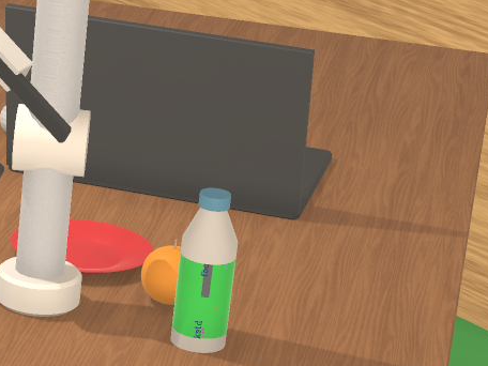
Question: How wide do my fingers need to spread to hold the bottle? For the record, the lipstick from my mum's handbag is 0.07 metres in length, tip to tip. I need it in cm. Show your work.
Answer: Distance ≈ 214.5 cm
Edges: (178, 266), (233, 273)
Span in pixels = sqrt((233 - 178)^2 + (273 - 266)^2) = 55 px
Focal length ≈ 2230 px
Real span = distance * span in pixels / focal length = 214.5 * 55 / 2230 = 5.3 cm
